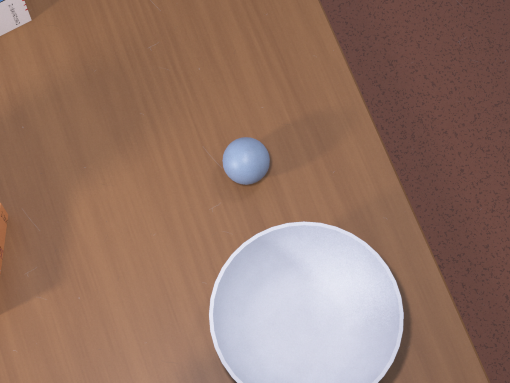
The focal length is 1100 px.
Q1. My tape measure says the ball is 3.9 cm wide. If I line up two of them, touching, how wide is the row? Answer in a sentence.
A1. That comes to 7.8 cm.

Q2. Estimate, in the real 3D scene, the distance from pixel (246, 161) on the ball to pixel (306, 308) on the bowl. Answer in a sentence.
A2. It comes to 13.1 cm.

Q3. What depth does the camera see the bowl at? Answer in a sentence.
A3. That's 90.6 cm.

